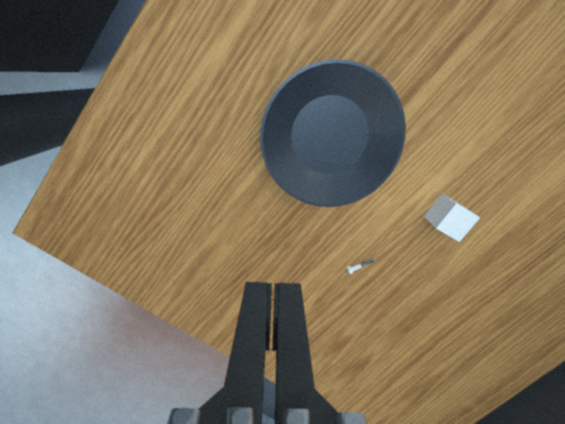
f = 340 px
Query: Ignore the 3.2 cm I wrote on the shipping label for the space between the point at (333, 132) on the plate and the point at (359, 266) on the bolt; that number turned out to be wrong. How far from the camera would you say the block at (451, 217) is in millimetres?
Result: 364 millimeters or so.
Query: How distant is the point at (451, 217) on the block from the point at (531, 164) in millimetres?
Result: 114 millimeters
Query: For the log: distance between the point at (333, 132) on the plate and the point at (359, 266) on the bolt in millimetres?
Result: Close to 167 millimeters.
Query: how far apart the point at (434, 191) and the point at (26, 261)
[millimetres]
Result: It comes to 1331 millimeters.
